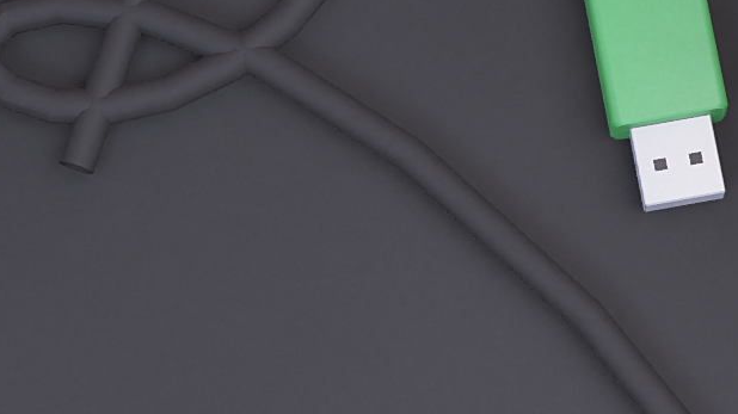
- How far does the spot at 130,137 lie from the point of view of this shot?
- Around 44.5 cm.
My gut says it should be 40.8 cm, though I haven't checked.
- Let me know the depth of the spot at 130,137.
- Around 44.5 cm.
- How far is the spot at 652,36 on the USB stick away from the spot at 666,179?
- Around 2.1 cm.
